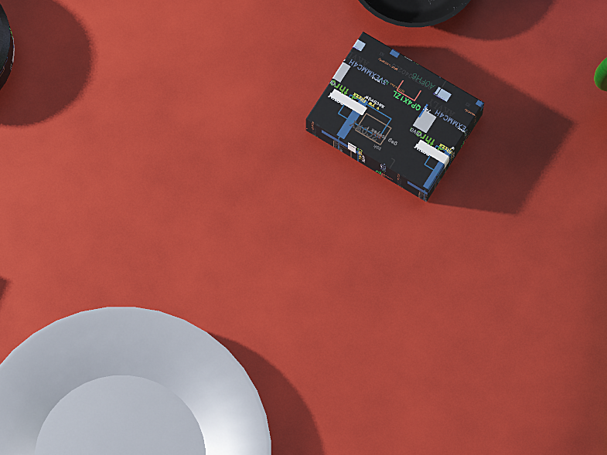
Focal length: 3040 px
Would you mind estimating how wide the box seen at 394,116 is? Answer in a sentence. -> The width of the box seen at 394,116 is 0.09 metres.
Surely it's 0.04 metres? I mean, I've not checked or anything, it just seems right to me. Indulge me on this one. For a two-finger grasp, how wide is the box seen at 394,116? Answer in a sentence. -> The box seen at 394,116 measures 0.09 metres across.
